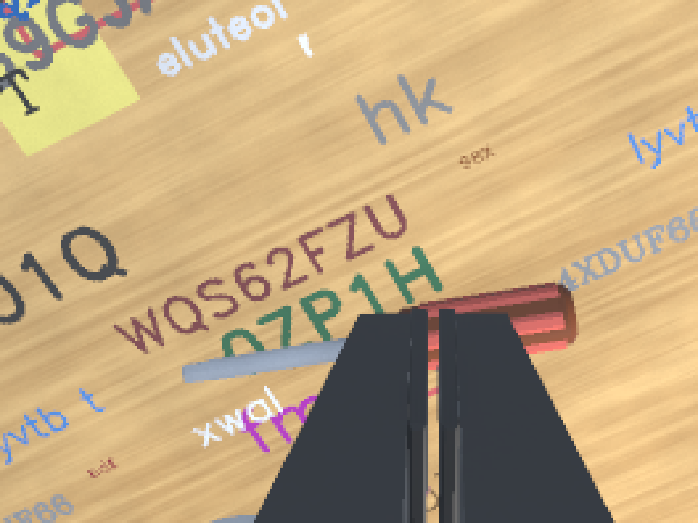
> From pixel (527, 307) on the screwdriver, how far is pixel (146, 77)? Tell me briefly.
Just about 16.1 cm.
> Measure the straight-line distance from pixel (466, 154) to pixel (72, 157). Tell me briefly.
roughly 14.4 cm
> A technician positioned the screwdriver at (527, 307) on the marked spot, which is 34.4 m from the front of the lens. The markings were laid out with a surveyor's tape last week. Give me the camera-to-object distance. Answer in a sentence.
I think there's been a mix-up: it looks like 34.4 cm, not 34.4 m.
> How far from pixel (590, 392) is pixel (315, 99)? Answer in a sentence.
I'd say 16.6 cm.
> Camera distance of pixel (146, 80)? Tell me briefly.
Estimated at 33.2 cm.
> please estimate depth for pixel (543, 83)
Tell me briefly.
Maybe 32.2 cm.
